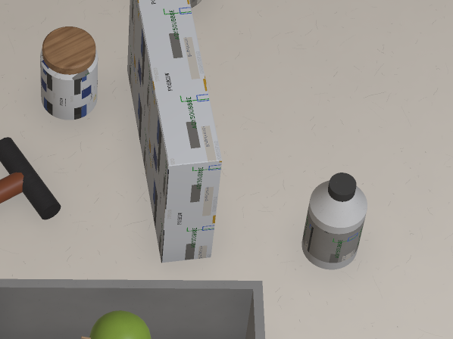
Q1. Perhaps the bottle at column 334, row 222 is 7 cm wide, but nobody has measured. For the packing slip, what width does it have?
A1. It's about 6 cm across.

